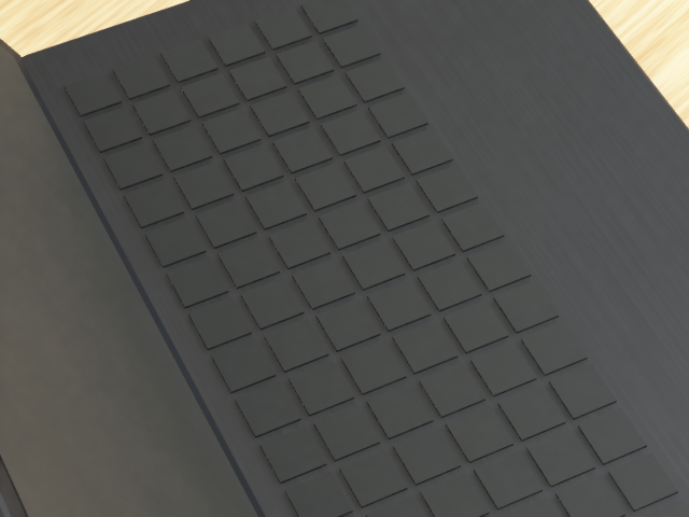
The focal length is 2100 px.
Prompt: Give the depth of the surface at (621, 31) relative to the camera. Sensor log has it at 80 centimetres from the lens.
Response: 80 centimetres

